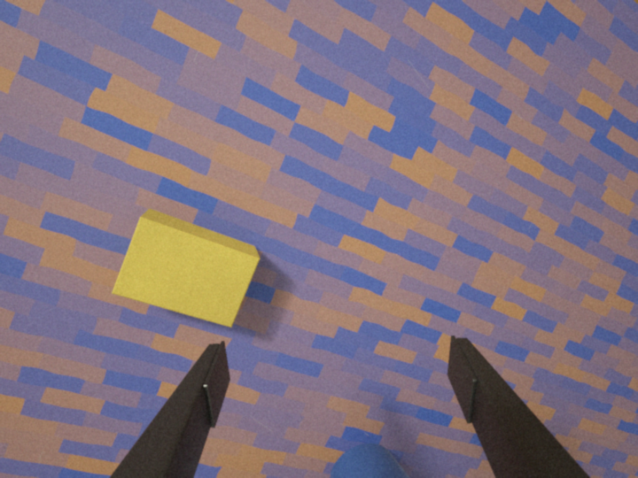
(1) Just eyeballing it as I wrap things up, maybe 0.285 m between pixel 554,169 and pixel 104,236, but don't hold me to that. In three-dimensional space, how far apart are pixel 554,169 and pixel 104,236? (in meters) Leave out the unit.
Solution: 0.333
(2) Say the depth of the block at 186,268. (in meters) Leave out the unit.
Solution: 0.227
